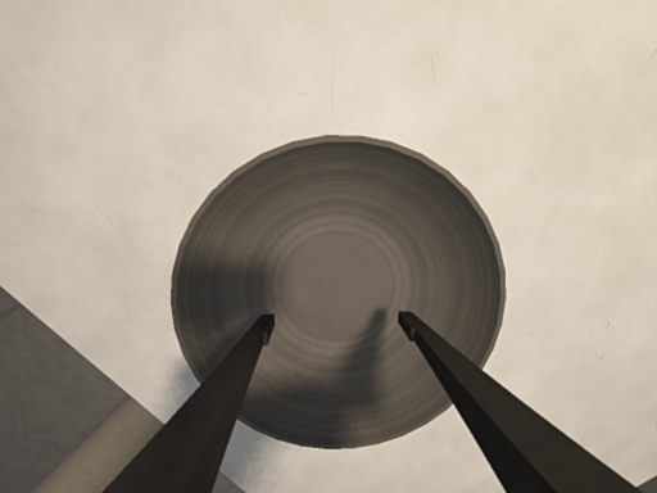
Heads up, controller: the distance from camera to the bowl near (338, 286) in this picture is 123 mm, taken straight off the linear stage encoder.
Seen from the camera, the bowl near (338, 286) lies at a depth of 123 mm.
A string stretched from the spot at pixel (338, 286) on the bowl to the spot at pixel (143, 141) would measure 121 mm.
